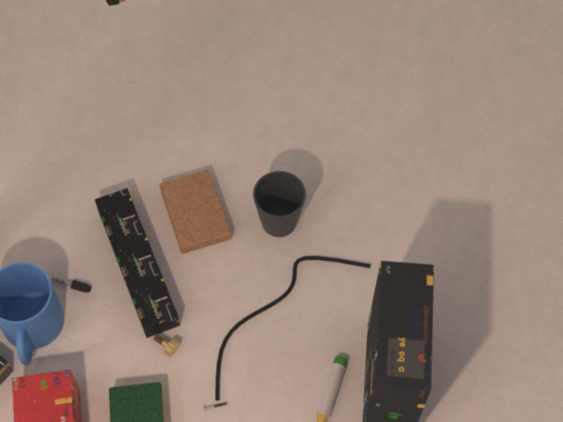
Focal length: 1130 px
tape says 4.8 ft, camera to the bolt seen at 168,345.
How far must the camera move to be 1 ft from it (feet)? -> That comes to 3.8 ft.
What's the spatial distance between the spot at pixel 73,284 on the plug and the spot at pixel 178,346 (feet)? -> Straight line: 0.6 ft.
